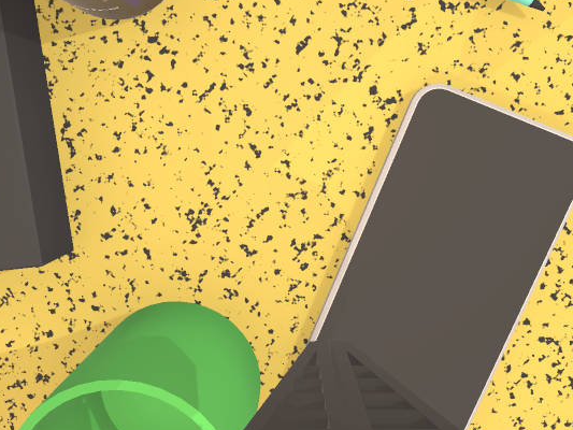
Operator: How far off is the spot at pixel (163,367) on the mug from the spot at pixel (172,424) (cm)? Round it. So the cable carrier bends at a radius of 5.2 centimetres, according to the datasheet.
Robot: 8 centimetres
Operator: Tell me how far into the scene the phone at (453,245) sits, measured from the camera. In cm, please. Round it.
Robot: 23 centimetres
